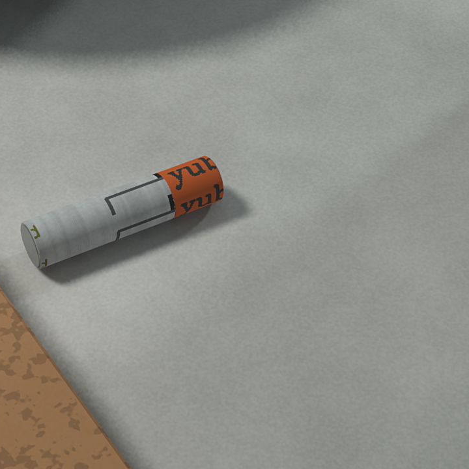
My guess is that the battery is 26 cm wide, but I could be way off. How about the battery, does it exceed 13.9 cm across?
No
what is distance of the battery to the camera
25.9 cm
